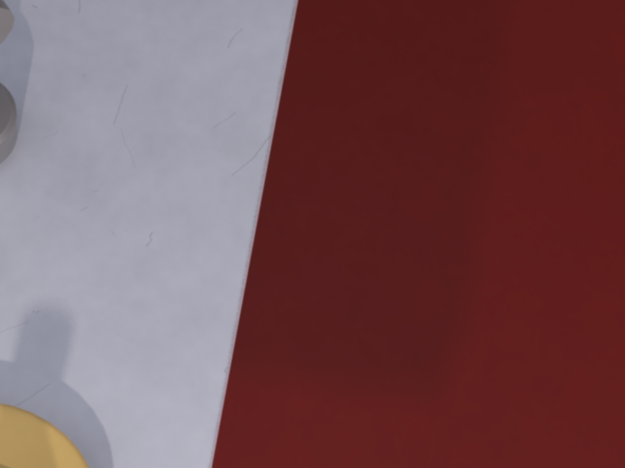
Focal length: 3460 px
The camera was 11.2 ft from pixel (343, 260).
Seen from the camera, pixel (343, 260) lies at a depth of 11.2 ft.
